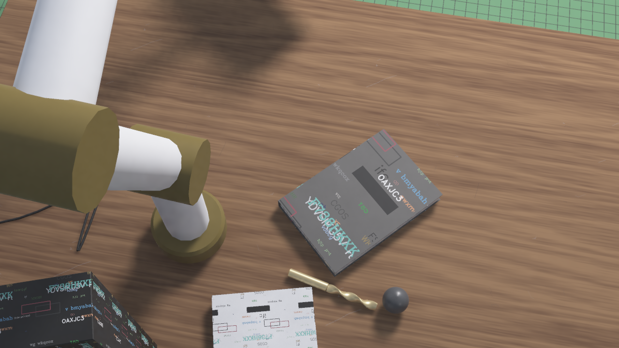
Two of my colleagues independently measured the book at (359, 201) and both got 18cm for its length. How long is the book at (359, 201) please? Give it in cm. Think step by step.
Actual span = 18.0 cm (given)
Answer: 18.0 cm
